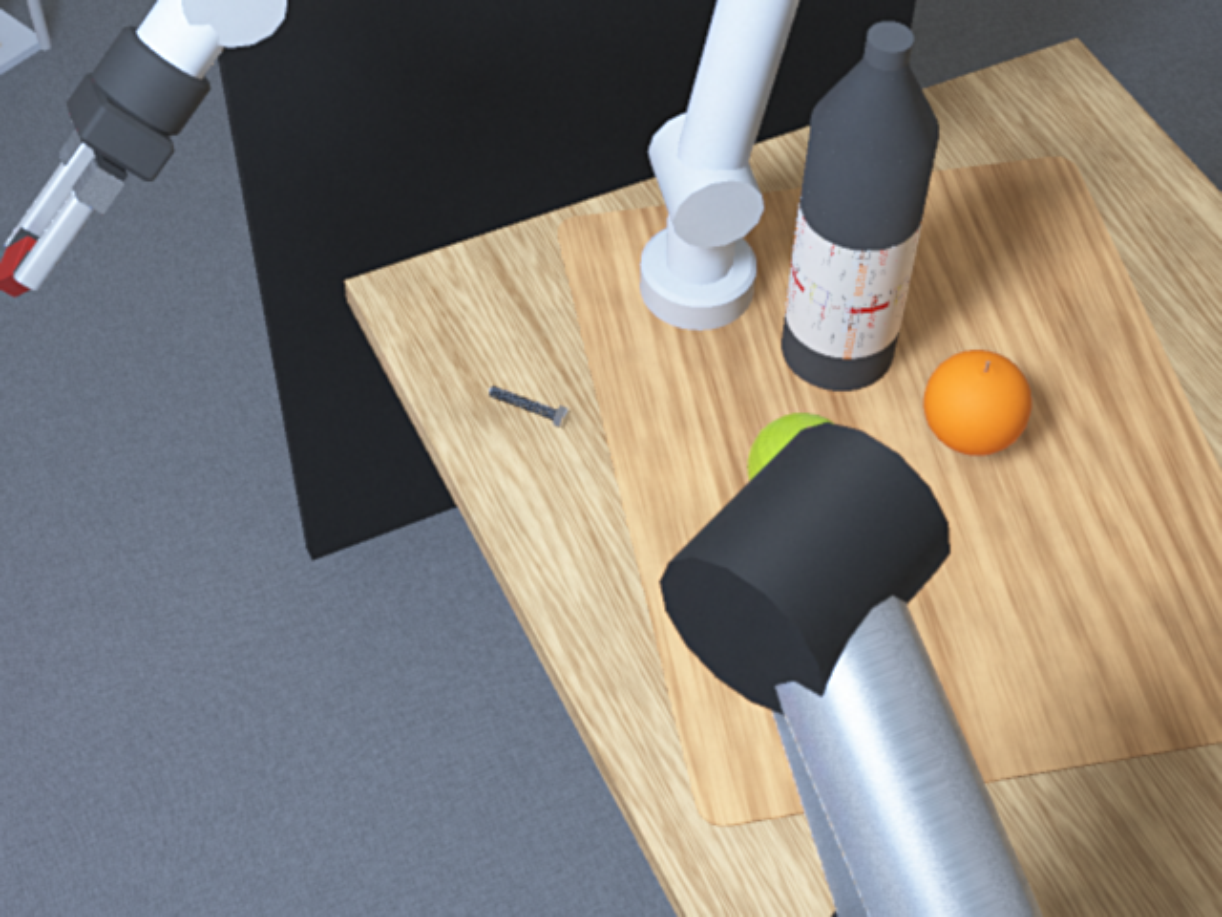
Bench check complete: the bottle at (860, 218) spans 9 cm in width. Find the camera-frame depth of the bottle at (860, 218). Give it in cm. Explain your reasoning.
Physical size ~ 9.0 cm (from the question)
Opposite edges: (801, 194), (921, 218)
Size in pixels = sqrt((921 - 801)**2 + (218 - 194)**2) = 122 px
Focal length ~ 1980 px
Distance from the camera = focal length * physical size / size in pixels = 1980 * 9.0 / 122 = 146.1 cm
